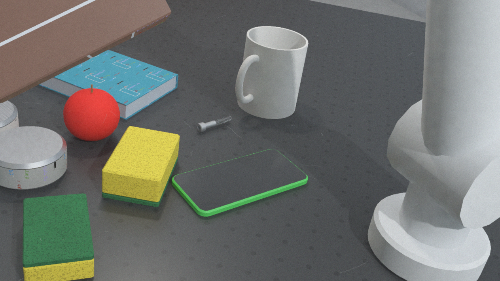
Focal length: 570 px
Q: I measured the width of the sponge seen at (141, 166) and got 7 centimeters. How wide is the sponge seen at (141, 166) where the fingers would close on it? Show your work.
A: True span ≈ 7.0 cm, as given
So the width is 7.0 cm.
